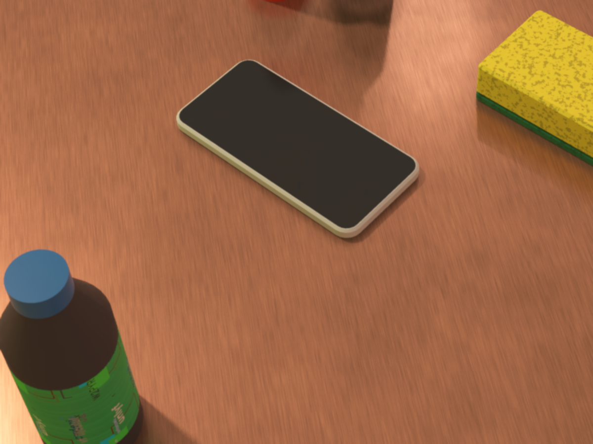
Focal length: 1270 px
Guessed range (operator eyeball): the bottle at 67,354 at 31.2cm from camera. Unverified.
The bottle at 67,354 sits 59.2cm from the camera.
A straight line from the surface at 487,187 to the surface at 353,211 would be 8.5cm long.
